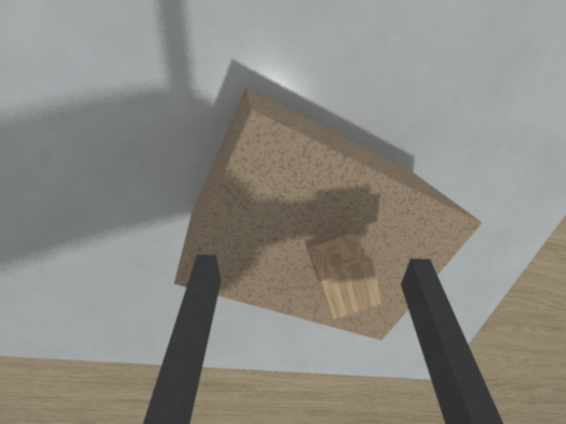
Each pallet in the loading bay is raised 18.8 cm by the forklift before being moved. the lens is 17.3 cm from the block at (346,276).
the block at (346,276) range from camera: 17.3 cm.
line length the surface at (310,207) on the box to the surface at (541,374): 248.9 cm.
